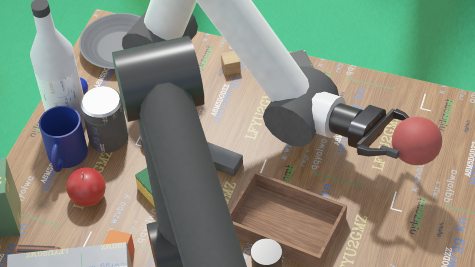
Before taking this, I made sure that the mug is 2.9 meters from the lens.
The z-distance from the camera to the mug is 2.9 meters.
